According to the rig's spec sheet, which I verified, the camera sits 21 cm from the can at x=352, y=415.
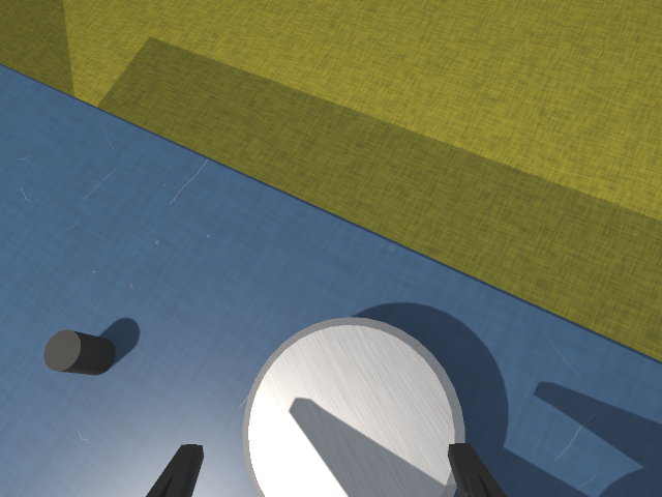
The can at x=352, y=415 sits 21 cm from the camera.
